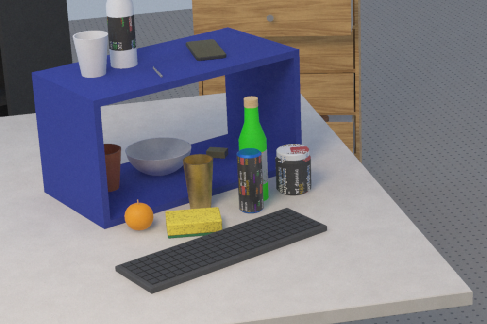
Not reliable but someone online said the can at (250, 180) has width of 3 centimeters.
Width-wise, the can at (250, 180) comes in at 5 centimeters.
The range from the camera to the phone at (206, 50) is 281 centimeters.
